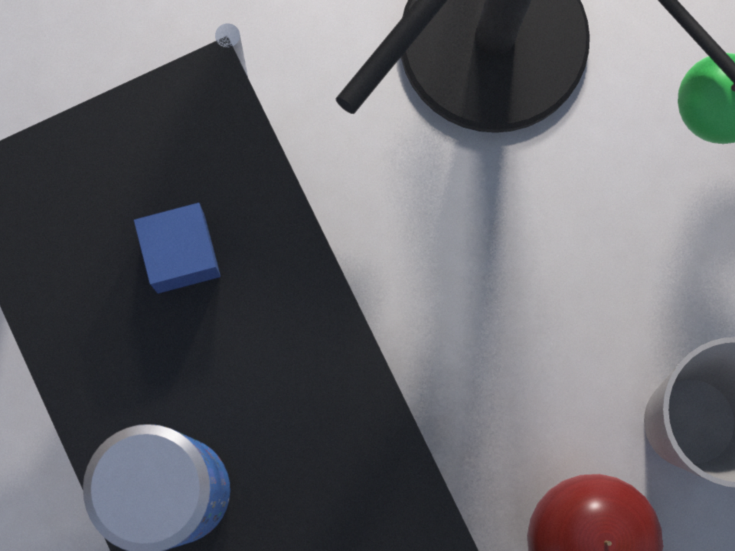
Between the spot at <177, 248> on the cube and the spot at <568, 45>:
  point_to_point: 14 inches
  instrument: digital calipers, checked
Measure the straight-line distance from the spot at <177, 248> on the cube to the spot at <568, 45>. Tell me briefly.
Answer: 14 inches
